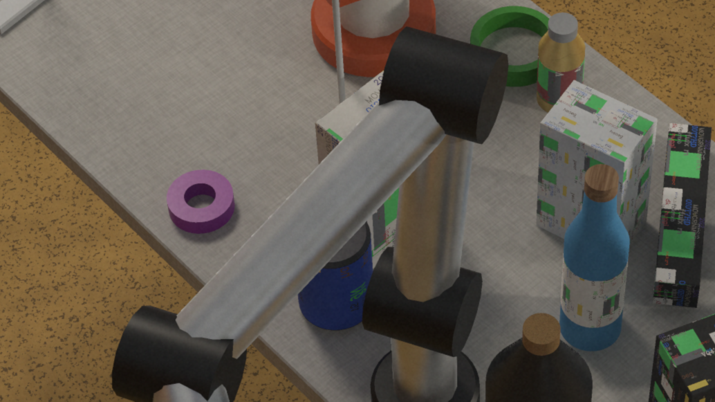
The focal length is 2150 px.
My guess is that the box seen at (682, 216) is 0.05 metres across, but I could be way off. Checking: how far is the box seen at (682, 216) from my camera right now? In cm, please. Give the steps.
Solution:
True span ≈ 4.3 cm
Opposite edges: (661, 213), (704, 217)
Span in the image = sqrt((704 - 661)^2 + (217 - 213)^2) = 43 px
Depth = focal length * true span / span in the image = 2150 * 4.3 / 43 = 215.0 cm
